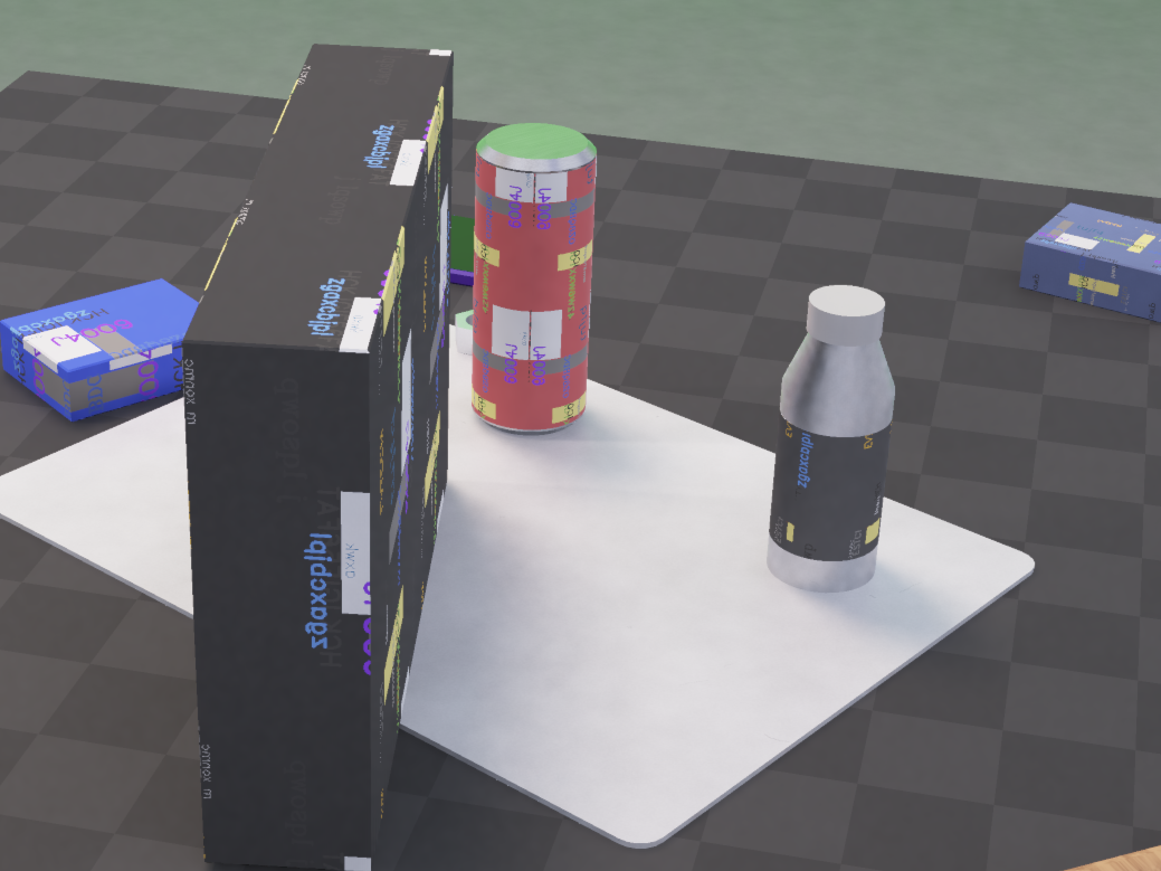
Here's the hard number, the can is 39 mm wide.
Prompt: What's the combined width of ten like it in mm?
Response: 390 mm

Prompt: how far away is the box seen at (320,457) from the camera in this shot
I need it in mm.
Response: About 570 mm

